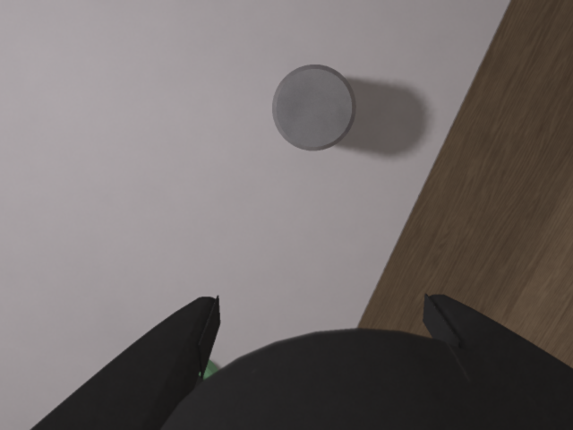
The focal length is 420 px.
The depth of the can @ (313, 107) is 36.4 centimeters.
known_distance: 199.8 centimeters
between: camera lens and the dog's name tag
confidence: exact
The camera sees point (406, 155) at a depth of 48 centimeters.
